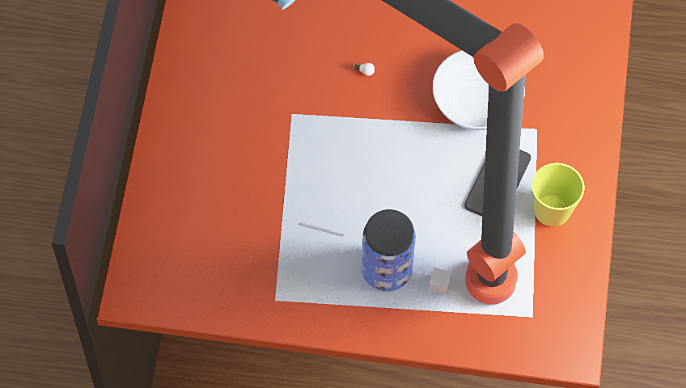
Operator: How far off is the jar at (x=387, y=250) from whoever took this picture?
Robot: ~10.2 ft
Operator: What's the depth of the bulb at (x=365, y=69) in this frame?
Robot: ~11.2 ft
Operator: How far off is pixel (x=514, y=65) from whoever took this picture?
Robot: ~8.6 ft
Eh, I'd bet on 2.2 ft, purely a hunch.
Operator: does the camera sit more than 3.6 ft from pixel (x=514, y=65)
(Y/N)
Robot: Y
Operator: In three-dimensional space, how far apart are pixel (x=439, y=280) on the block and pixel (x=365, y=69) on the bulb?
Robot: ~1.4 ft
